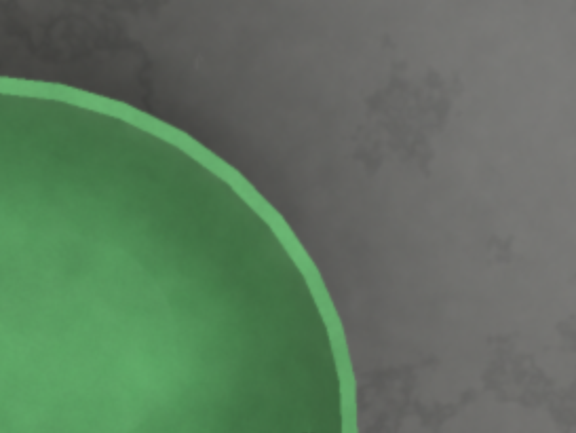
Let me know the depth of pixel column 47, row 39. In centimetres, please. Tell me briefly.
Approximately 20 centimeters.
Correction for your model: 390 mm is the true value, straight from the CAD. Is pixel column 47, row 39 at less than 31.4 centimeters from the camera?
nope
